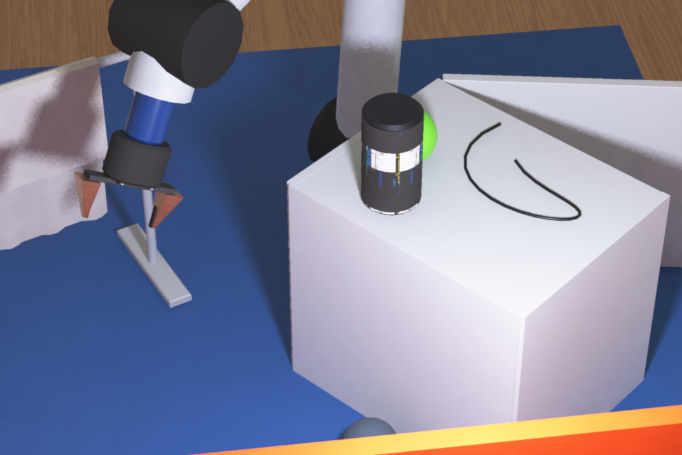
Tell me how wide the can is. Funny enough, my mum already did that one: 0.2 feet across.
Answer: 0.2 feet
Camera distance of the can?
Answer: That's 6 feet.
